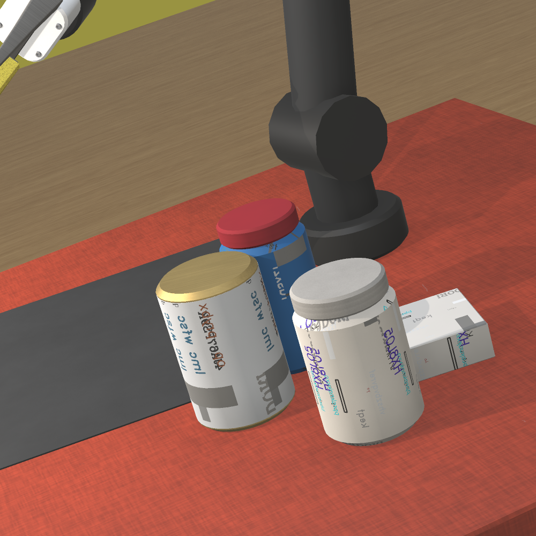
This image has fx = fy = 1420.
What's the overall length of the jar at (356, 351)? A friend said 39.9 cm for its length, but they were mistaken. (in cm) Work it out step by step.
Depth ≈ 92.9 cm
Edge pixels: (331, 262), (382, 442)
Size in the image = √((382 − 331)² + (442 − 262)²) = 187 px
Real size = depth × size in the image / focal length = 92.9 × 187 / 1420 = 12.2 cm
